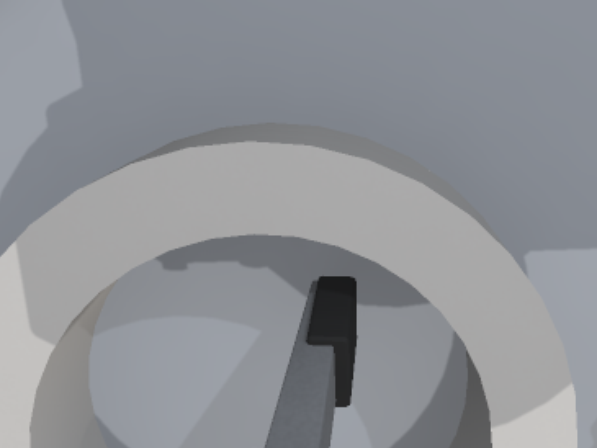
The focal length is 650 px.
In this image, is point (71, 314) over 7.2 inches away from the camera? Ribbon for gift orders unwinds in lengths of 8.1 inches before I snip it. Nope.
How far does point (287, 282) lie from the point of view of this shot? 5.2 inches.
